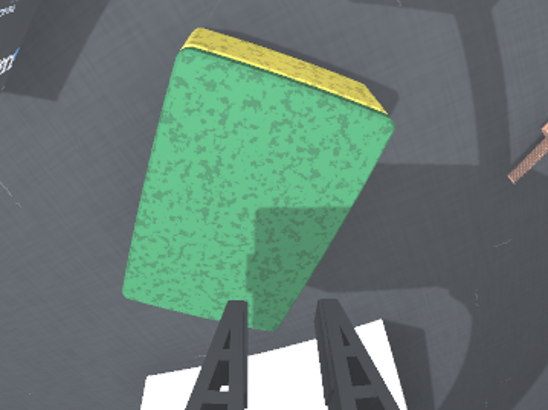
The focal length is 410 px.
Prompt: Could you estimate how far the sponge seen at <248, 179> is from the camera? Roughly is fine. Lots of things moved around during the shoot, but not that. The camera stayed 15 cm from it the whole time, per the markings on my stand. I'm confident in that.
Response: That's given as 15 cm.

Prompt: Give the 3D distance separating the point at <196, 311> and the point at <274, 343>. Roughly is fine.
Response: 11 cm

